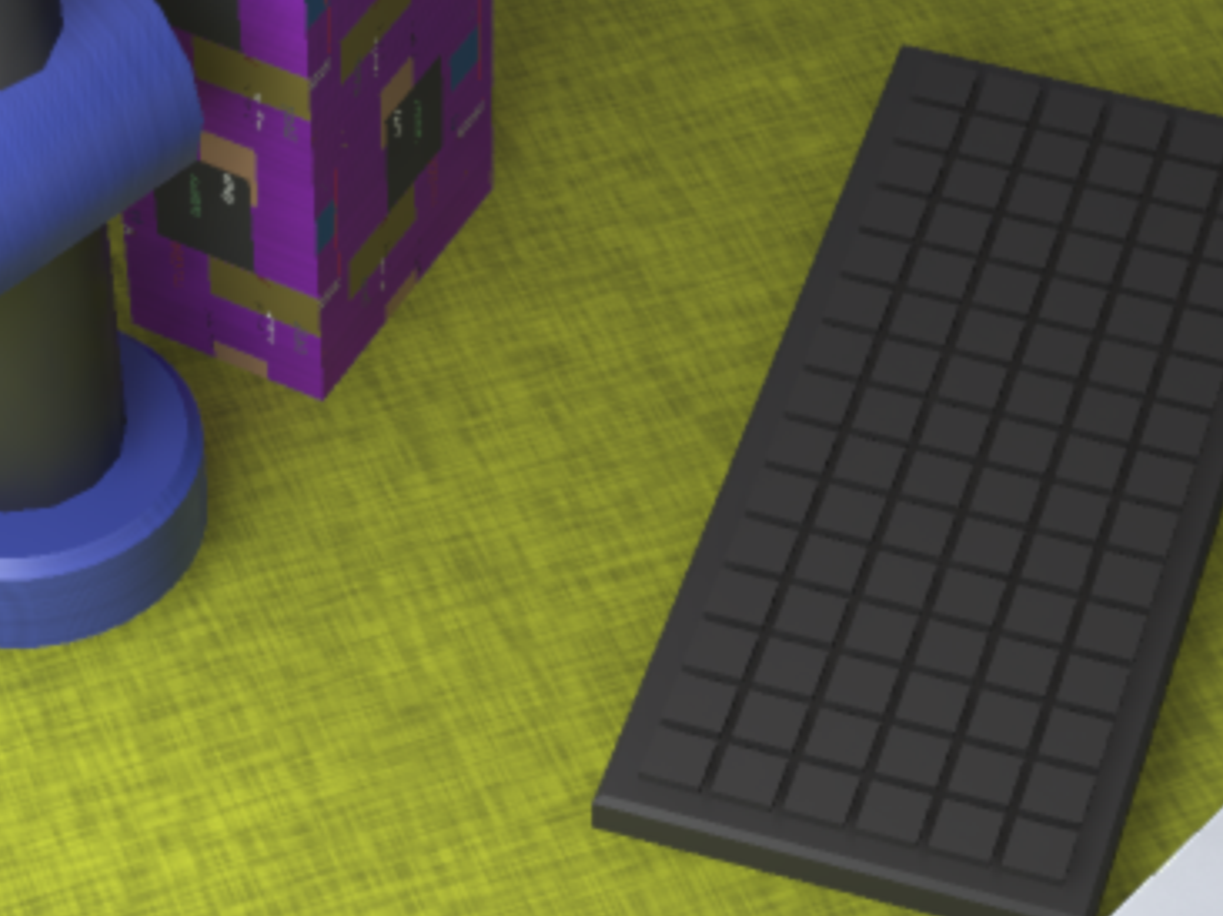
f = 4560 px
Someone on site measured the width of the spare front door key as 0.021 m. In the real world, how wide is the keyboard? 0.13 m
